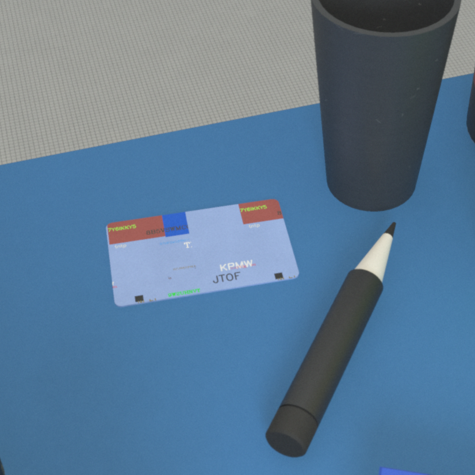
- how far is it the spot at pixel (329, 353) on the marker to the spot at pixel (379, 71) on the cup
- around 12.3 centimetres
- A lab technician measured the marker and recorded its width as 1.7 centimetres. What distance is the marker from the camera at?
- around 40.3 centimetres
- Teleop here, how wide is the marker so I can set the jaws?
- 1.7 centimetres
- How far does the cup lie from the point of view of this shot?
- around 41.6 centimetres
